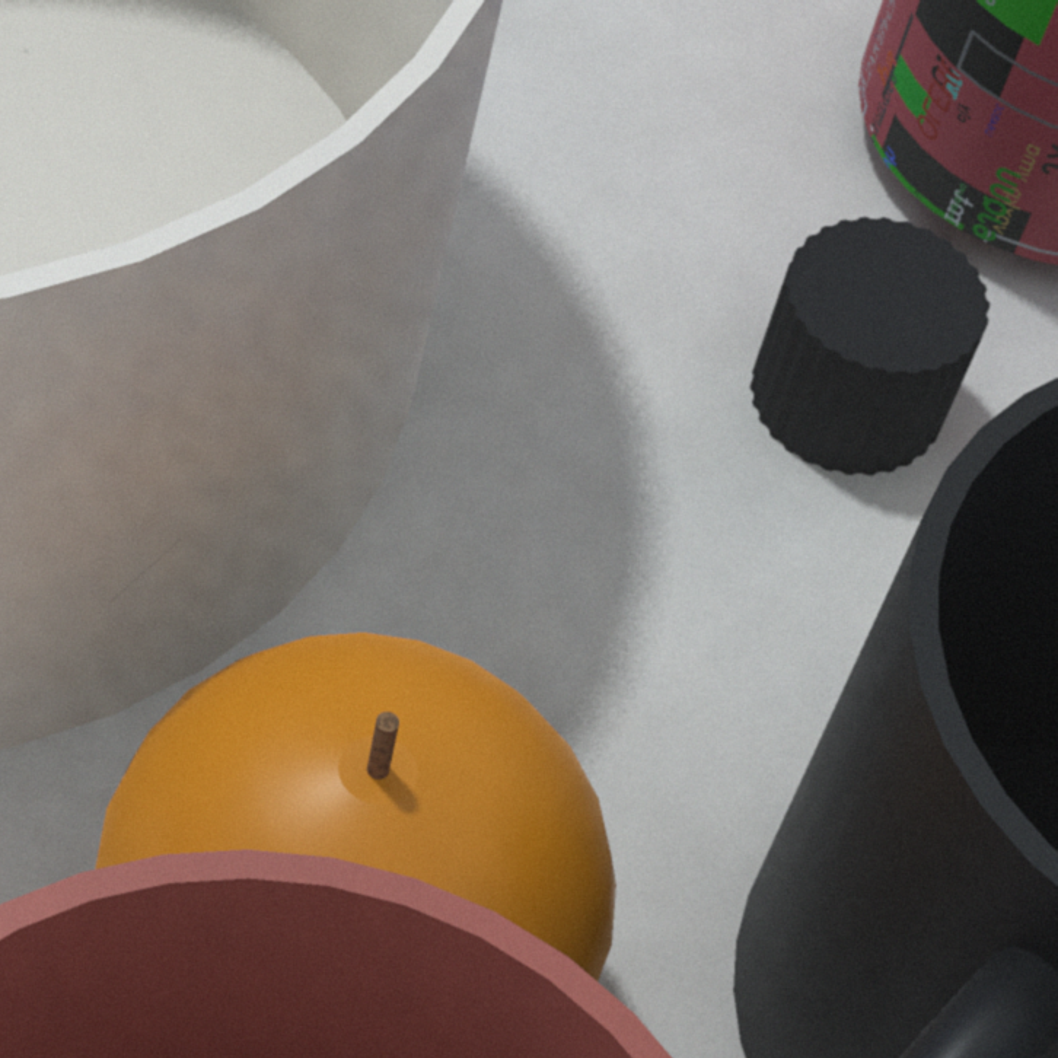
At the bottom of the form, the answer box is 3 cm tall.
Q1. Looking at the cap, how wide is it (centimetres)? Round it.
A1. 3 cm

